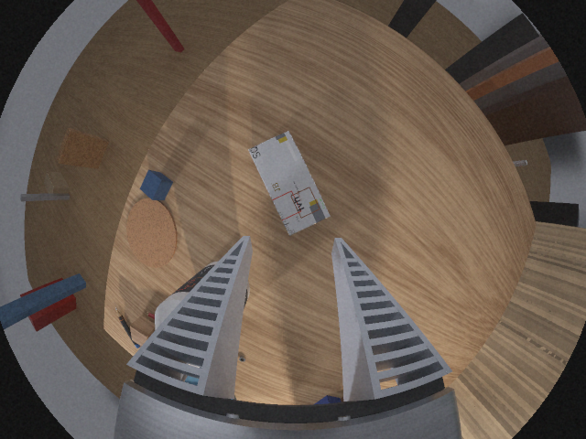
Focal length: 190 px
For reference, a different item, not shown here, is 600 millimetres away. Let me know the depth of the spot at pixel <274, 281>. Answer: 228 millimetres
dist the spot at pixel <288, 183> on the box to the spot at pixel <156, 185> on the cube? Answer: 158 millimetres
